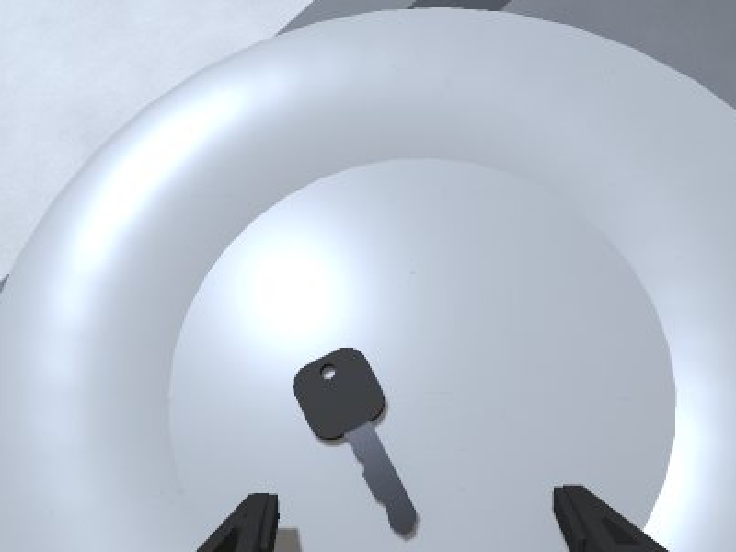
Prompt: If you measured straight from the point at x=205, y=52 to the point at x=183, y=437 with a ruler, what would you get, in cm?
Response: My estimate is 13.1 centimeters.

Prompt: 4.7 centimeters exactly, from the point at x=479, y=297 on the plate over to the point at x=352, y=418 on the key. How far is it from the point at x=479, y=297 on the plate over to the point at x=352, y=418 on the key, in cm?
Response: I get 4.7 centimeters.

